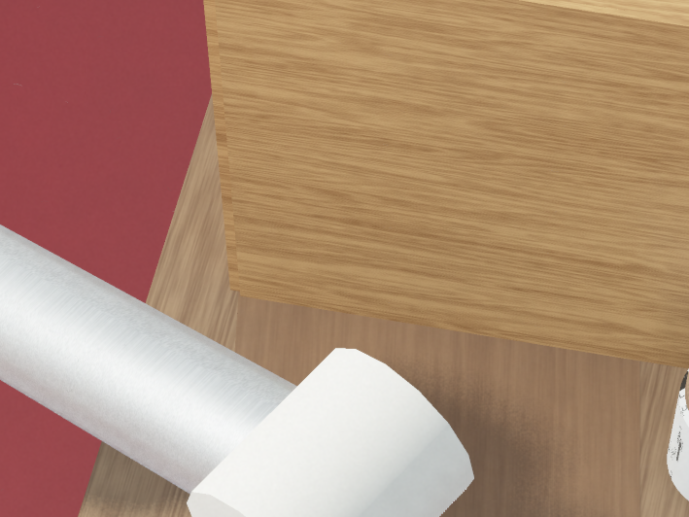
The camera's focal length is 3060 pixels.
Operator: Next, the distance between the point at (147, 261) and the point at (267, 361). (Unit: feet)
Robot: Approx. 2.8 ft
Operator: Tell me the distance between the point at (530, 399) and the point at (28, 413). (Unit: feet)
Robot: Approx. 2.9 ft
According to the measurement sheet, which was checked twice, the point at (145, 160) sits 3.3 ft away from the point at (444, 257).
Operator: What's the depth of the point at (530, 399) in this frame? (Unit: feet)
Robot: Approx. 6.8 ft
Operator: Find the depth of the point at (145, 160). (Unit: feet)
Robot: Approx. 9.8 ft
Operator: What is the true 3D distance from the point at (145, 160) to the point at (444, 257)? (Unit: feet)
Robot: 3.3 ft
